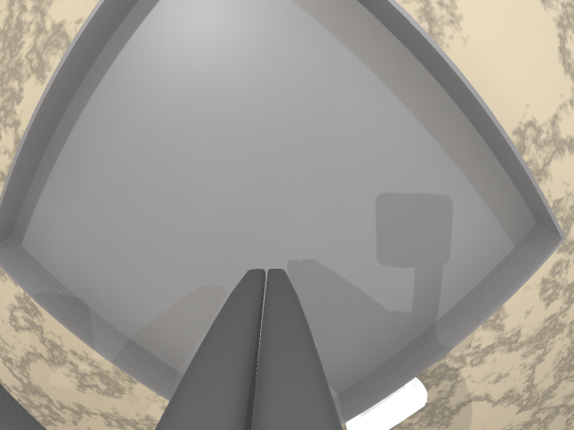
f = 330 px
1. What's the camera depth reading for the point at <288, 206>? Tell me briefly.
The camera depth at the point at <288, 206> is 168 millimeters.
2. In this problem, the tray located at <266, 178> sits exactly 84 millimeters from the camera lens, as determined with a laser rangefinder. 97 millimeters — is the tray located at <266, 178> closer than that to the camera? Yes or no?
Yes
